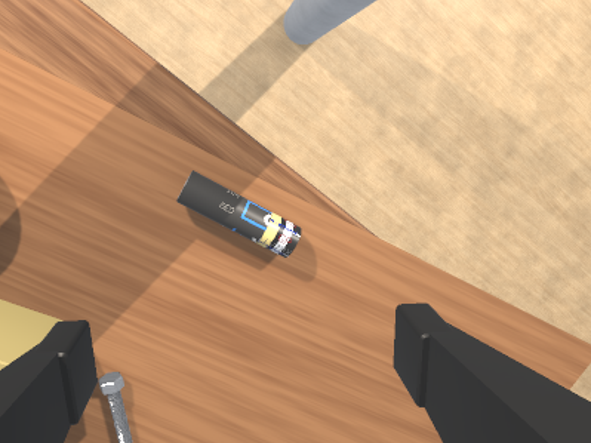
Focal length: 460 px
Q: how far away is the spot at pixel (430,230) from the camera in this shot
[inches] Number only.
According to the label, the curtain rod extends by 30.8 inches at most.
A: 46.3
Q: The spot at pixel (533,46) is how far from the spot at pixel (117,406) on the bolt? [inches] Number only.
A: 45.7
